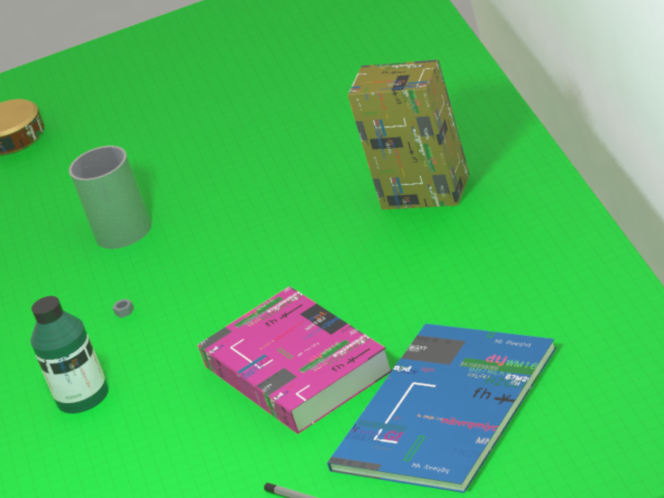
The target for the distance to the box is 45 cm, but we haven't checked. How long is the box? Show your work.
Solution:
Distance from the camera: about 249.4 cm
Edges: (389, 64), (428, 207)
Size in the image = sqrt((428 - 389)^2 + (207 - 64)^2) = 148 px
Focal length: about 2250 px
True size = distance from the camera * size in the image / focal length = 249.4 * 148 / 2250 = 16.4 cm
